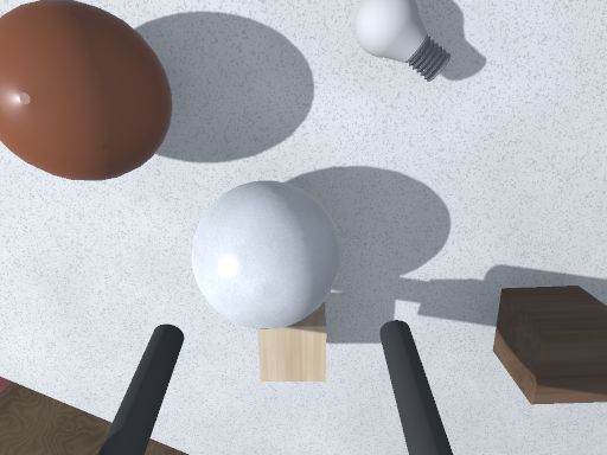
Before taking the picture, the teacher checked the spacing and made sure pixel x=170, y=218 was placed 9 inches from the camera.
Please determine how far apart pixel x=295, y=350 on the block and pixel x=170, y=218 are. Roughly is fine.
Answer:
around 4 inches
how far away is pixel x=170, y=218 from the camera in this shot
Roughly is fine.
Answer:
9 inches
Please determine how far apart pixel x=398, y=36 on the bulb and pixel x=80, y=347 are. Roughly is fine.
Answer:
around 11 inches
